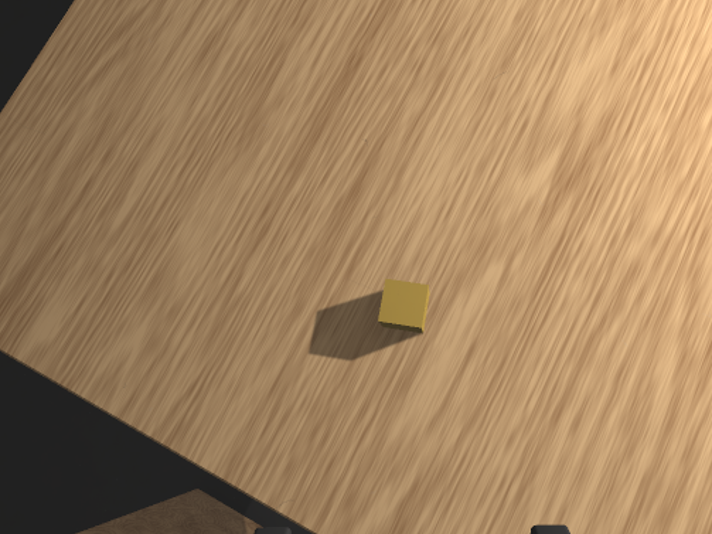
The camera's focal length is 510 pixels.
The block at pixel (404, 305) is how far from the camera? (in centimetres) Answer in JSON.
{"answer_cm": 33}

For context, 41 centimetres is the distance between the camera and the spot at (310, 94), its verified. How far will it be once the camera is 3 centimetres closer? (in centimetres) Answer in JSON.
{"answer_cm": 38}

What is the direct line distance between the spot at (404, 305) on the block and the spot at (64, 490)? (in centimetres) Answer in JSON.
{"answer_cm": 135}

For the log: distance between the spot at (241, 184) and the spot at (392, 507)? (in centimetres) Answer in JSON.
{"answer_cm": 26}

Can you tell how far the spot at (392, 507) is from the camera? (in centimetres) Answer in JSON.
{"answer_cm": 32}

